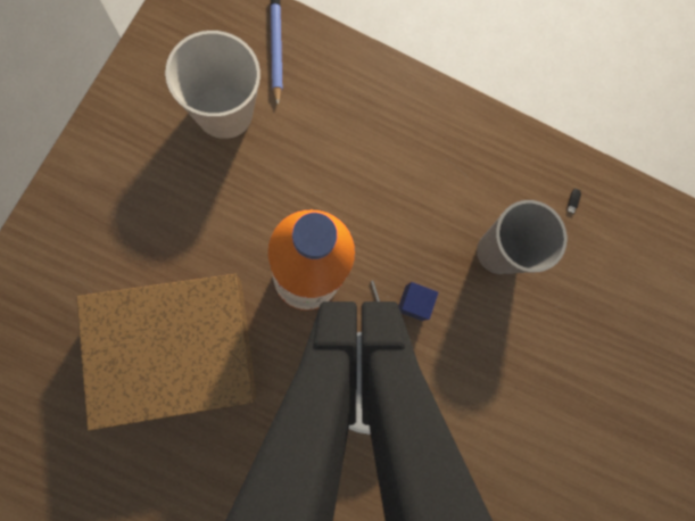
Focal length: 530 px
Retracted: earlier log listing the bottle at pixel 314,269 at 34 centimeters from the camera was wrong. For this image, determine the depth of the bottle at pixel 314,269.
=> 38.3 centimeters
